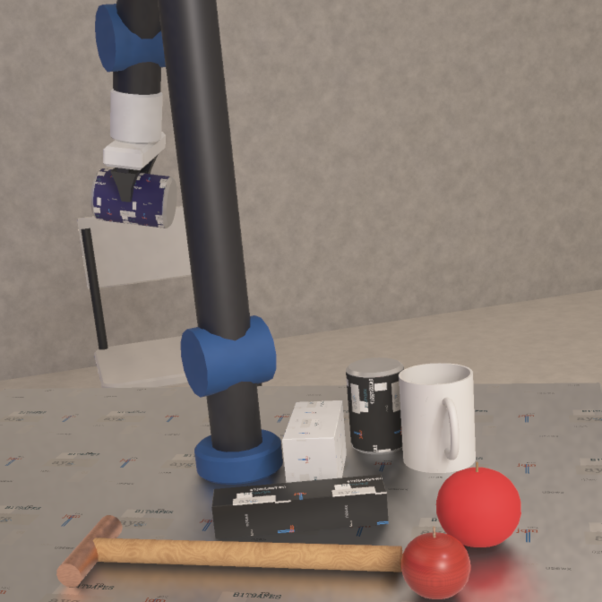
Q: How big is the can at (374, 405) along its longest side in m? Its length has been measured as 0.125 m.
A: 0.125
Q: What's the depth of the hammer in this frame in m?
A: 0.941
